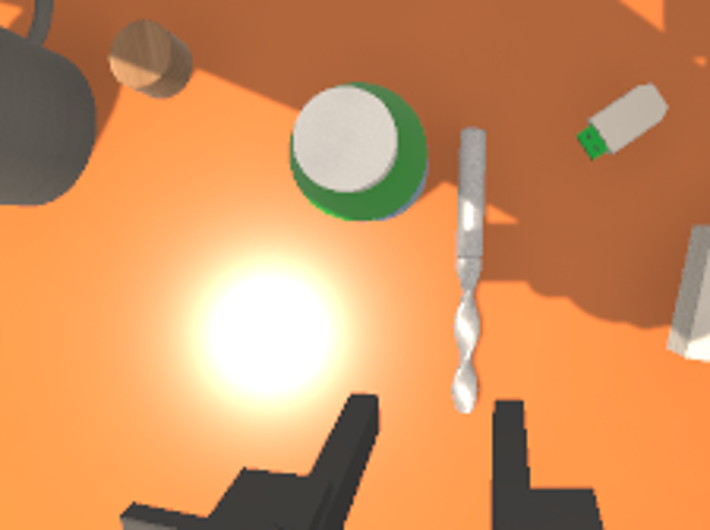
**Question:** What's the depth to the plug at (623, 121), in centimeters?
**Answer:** approx. 28.3 cm

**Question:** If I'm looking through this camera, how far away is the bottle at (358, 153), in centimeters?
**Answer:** approx. 19 cm

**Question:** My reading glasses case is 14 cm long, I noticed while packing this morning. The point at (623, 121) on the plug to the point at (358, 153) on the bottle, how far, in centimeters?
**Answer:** approx. 15.6 cm

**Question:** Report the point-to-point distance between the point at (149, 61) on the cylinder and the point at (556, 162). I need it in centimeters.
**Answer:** approx. 19.1 cm

